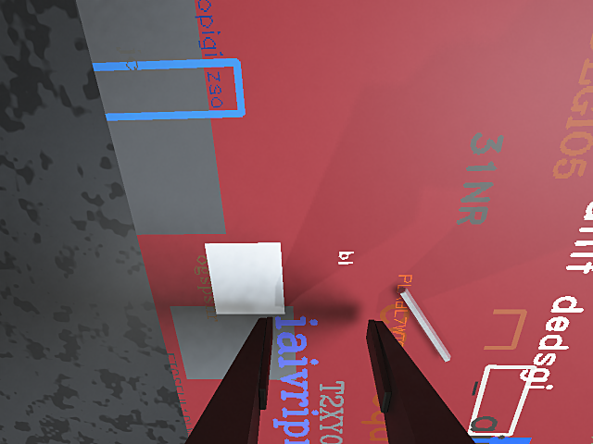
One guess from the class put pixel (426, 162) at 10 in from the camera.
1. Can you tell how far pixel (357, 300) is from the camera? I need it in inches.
The camera is separated from pixel (357, 300) by 5.9 in.
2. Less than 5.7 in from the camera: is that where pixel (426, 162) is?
yes
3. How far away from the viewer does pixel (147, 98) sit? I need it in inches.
Pixel (147, 98) has a depth from the camera of 4.6 in.
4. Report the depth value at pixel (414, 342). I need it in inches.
Pixel (414, 342) is at a depth of 6.3 in.
